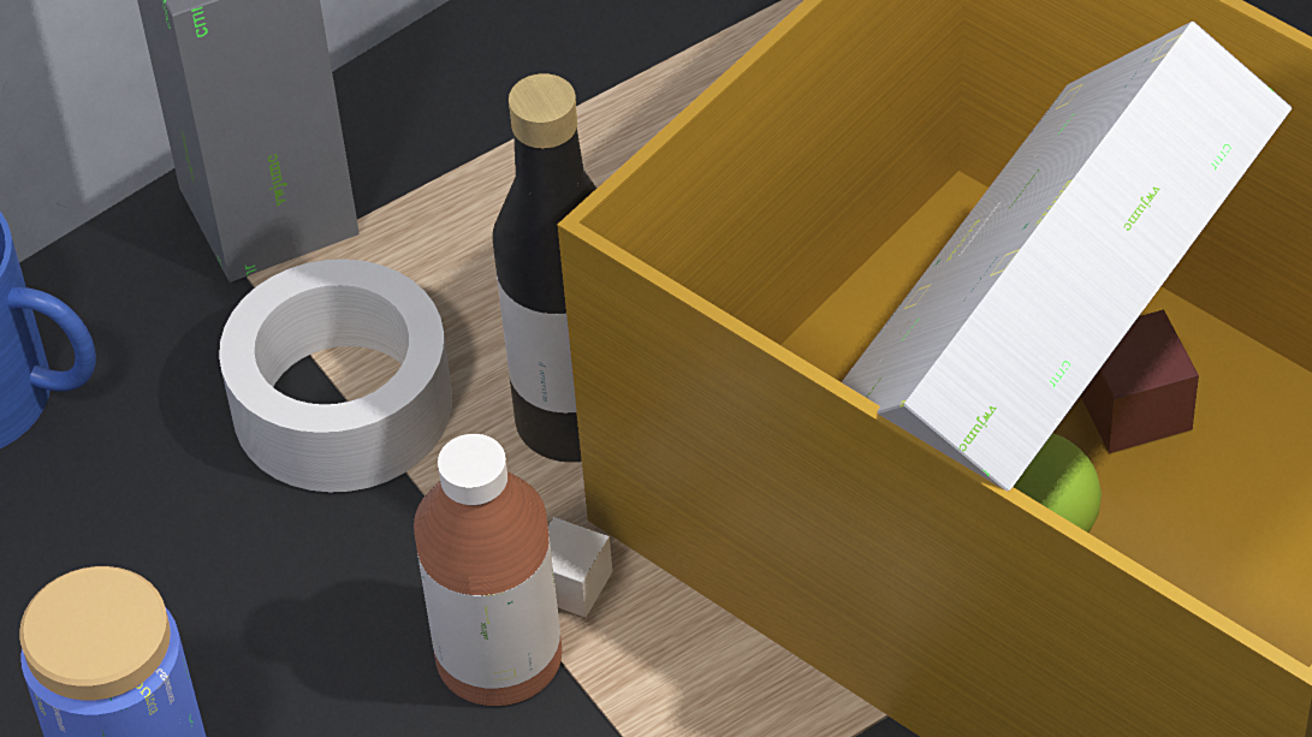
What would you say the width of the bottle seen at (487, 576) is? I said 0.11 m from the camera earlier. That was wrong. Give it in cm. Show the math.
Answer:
Distance from the camera ~ 165.0 cm
Edge pixels: (422, 578), (550, 560)
Size in pixels = sqrt((550 - 422)**2 + (578 - 560)**2) = 129 px
Focal length ~ 3630 px
Actual size = distance from the camera * size in pixels / focal length = 165.0 * 129 / 3630 = 5.9 cm
